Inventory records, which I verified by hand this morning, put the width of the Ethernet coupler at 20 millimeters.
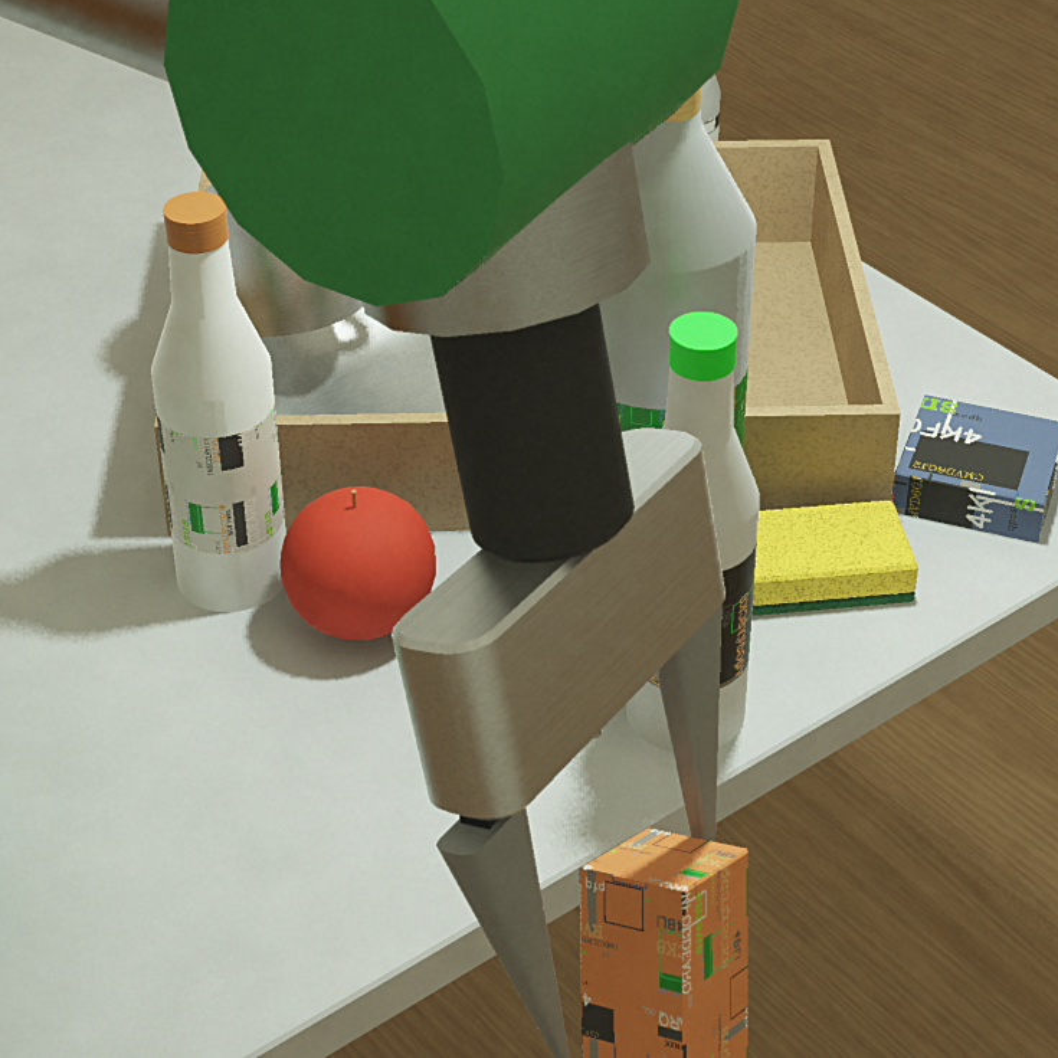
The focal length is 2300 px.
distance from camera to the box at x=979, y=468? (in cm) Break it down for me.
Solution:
True size: about 8.4 cm
Endpoints: (903, 451), (1054, 483)
Apparent size = sqrt((1054 - 903)^2 + (483 - 451)^2) = 154 px
Distance = focal length * true size / apparent size = 2300 * 8.4 / 154 = 125.5 cm
